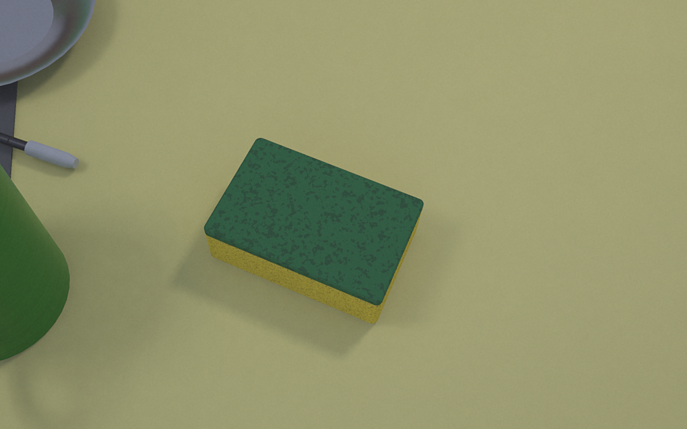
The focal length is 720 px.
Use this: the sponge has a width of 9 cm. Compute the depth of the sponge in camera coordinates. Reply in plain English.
47.6 cm from the camera.
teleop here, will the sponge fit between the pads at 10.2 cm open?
Yes.
